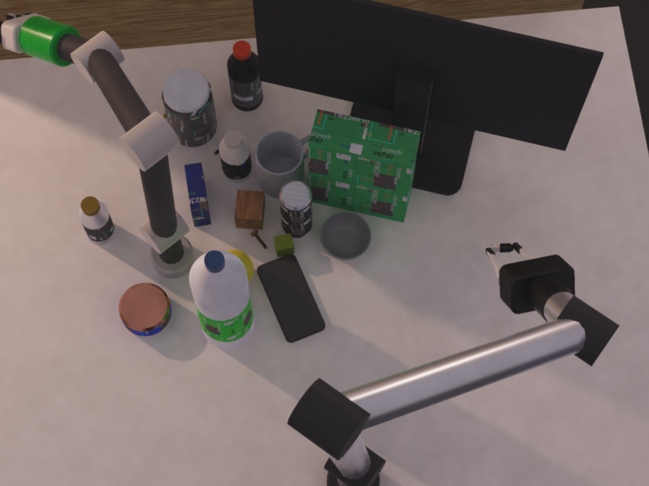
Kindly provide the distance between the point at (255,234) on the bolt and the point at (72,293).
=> 32 cm.
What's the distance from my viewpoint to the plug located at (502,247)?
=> 200 cm.
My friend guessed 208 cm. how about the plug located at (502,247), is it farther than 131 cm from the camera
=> Yep.
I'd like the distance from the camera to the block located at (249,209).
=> 229 cm.
